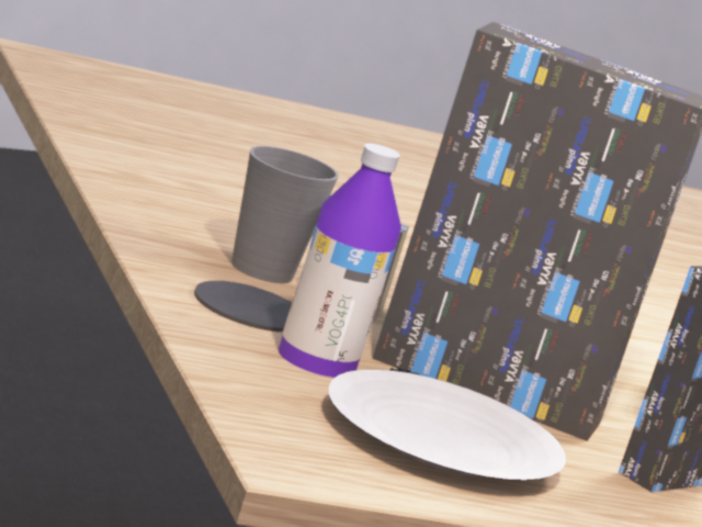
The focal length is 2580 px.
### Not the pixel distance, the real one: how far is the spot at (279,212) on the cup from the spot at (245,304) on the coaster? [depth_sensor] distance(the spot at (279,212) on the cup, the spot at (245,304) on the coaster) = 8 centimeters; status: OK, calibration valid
8 centimeters

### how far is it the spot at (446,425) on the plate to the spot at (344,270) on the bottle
About 11 centimeters

